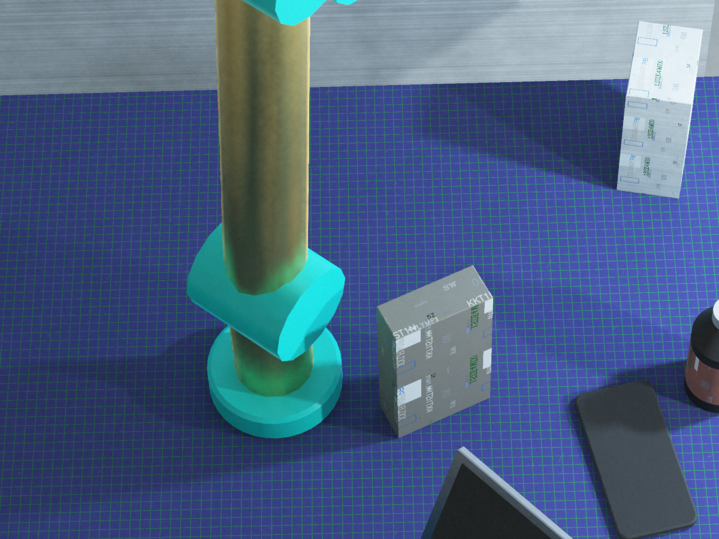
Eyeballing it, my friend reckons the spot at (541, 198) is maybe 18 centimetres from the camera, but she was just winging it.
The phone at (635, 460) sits 240 centimetres from the camera.
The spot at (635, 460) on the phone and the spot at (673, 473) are 4 centimetres apart.
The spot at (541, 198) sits 256 centimetres from the camera.
